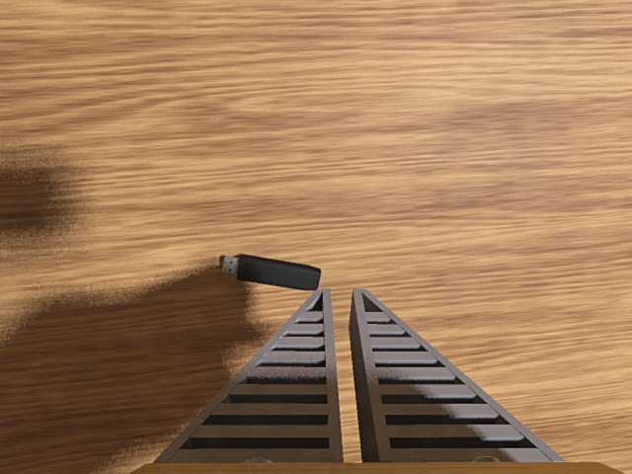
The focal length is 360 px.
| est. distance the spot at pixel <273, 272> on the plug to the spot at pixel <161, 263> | 2.1 inches. |
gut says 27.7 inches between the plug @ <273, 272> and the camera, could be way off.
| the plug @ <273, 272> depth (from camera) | 6.5 inches. |
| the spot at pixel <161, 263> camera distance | 6.6 inches. |
